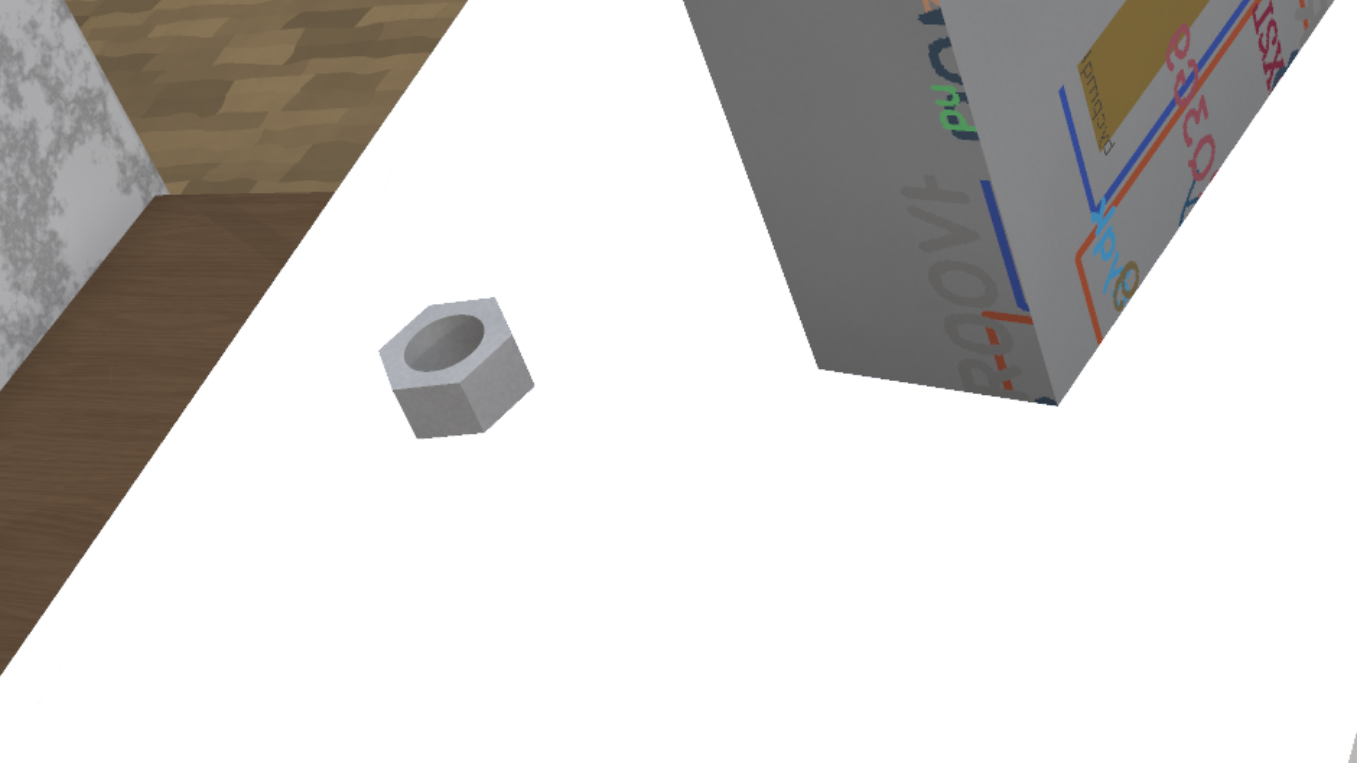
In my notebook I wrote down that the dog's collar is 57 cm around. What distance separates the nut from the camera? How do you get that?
Real size: about 1.9 cm
Endpoints: (396, 395), (515, 342)
Size in the image = sqrt((515 - 396)^2 + (395 - 342)^2) = 130 px
Focal length: about 2530 px
Depth = focal length * real size / size in the image = 2530 * 1.9 / 130 = 37.0 cm
